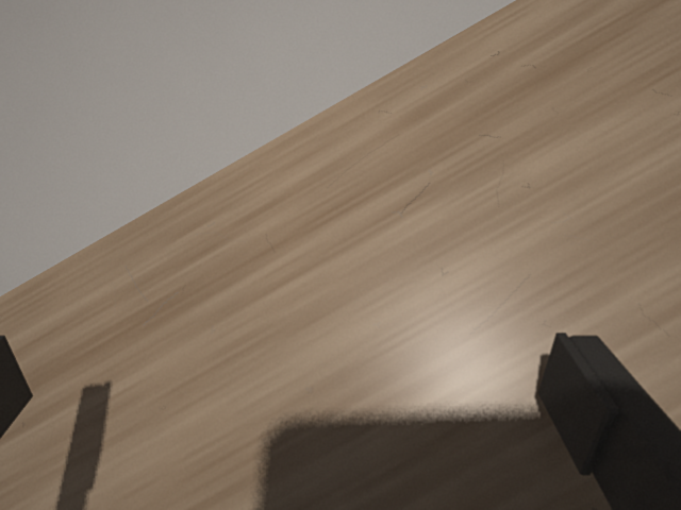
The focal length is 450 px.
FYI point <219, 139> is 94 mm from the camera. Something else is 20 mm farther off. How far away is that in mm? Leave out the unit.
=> 114
